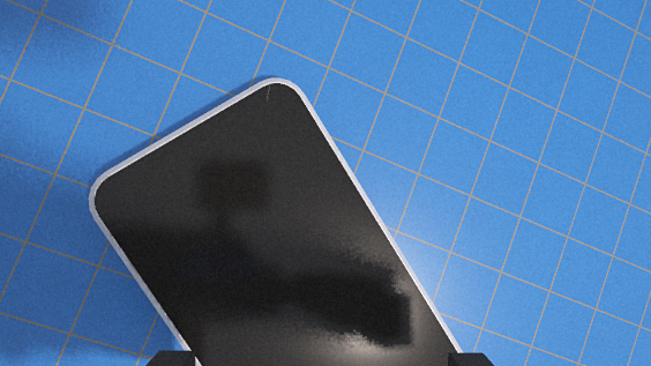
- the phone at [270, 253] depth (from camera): 13.7 cm
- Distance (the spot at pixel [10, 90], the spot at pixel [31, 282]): 5.6 cm
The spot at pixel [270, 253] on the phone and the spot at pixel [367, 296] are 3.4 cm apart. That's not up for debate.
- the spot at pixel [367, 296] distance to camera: 14.3 cm
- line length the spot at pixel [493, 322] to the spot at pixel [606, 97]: 9.6 cm
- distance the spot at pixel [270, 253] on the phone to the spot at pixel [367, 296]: 3.4 cm
